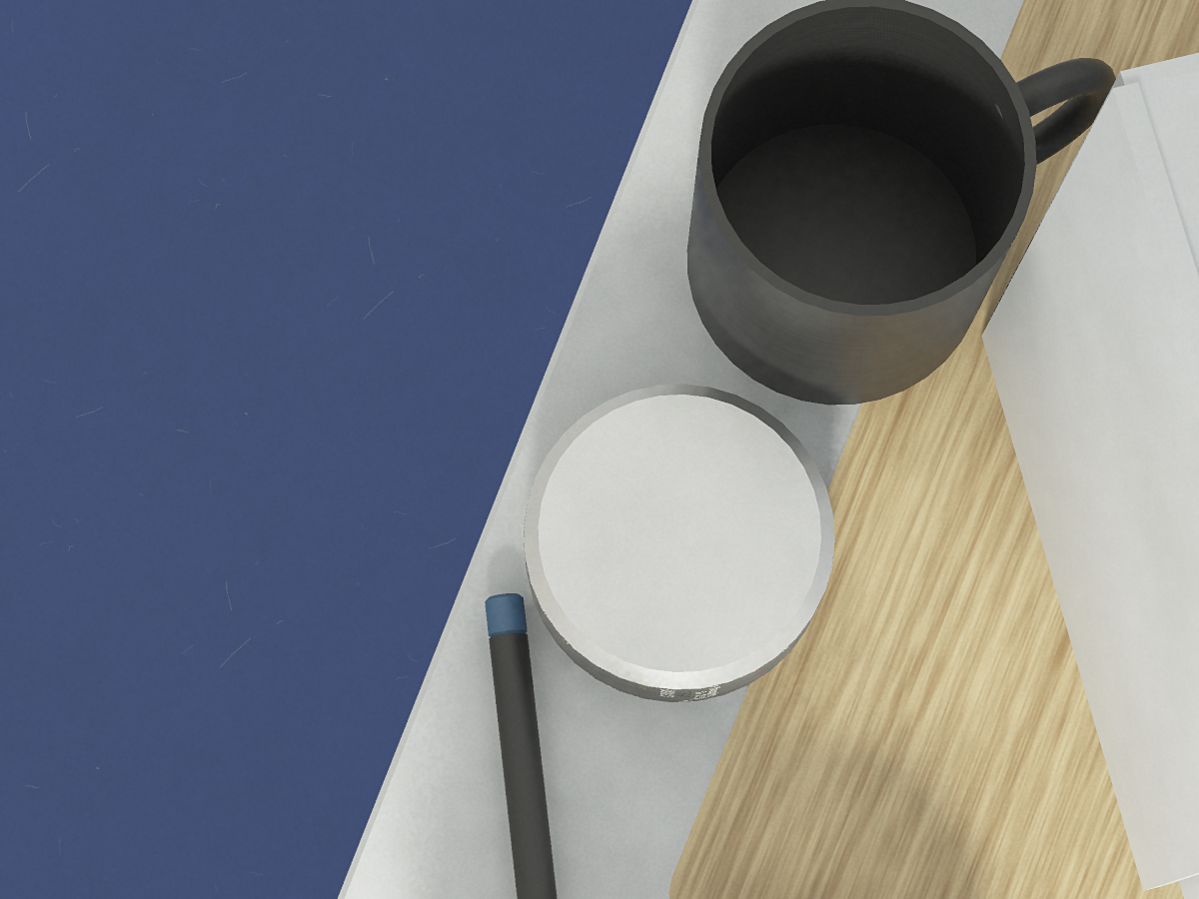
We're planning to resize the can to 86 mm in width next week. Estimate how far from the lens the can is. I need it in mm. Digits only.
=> 739
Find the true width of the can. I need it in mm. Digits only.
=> 84
